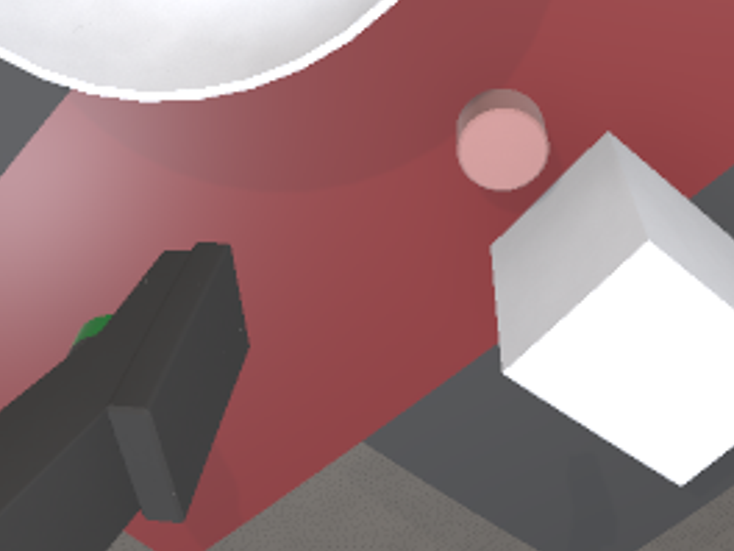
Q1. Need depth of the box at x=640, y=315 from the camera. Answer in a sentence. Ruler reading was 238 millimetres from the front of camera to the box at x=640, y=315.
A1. The scene depth at the box at x=640, y=315 is 238 millimetres.

